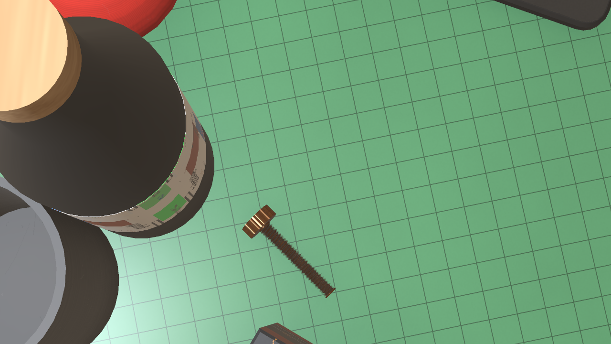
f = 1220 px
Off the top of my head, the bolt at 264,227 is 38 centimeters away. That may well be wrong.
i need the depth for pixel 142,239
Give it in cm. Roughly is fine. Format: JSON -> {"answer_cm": 50}
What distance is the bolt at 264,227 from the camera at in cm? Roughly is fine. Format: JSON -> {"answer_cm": 49}
